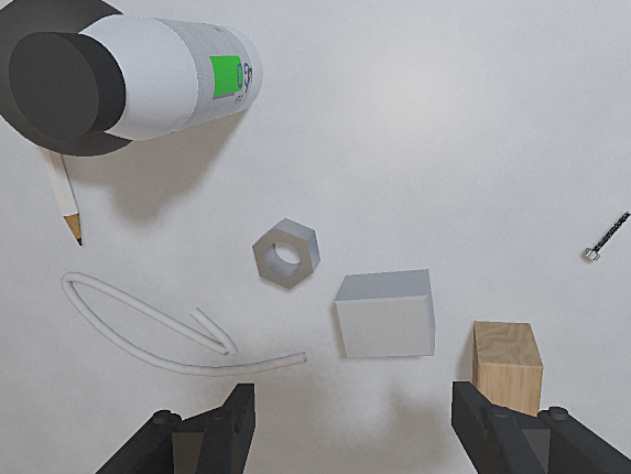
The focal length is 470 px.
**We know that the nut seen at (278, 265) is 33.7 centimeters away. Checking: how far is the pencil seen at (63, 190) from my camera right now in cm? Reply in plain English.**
Depth: 35.8 centimeters.

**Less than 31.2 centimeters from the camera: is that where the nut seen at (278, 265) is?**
no

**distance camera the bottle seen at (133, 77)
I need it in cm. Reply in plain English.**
18.9 centimeters.

